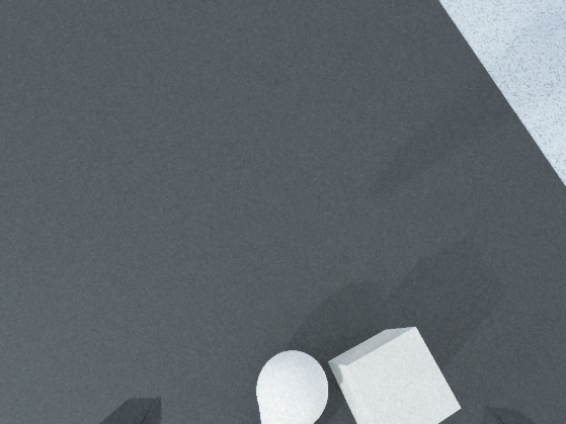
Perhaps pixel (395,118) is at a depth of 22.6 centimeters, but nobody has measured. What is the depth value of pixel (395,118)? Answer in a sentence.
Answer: The camera sees pixel (395,118) at a depth of 20 centimeters.
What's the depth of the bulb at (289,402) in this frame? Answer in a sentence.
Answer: In camera coordinates, the bulb at (289,402) has a depth of 12 centimeters.
